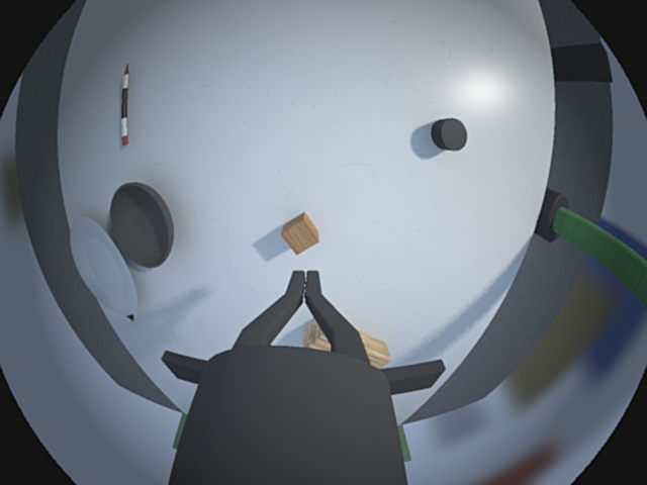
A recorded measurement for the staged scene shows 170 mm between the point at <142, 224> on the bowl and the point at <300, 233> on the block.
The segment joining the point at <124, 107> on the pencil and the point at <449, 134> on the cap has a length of 291 mm.
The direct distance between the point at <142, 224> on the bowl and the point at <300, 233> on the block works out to 170 mm.
